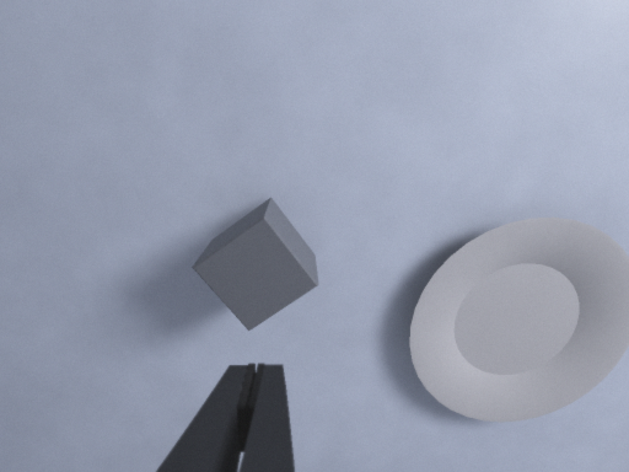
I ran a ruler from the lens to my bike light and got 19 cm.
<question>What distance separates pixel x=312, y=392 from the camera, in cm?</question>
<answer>28.9</answer>
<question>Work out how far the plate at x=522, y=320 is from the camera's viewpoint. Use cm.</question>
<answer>27.2</answer>
